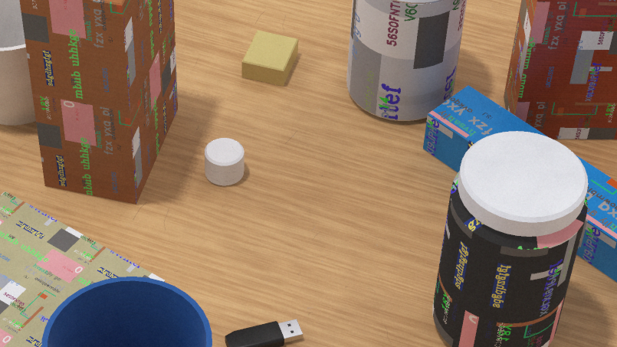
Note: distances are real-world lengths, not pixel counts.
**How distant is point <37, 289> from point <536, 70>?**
My estimate is 34.6cm.

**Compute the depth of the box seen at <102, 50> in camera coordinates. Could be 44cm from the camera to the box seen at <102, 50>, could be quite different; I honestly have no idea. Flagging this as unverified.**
Estimated at 84.9cm.

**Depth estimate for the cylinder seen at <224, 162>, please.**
93.9cm.

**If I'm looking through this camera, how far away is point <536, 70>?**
Somewhere near 94.9cm.

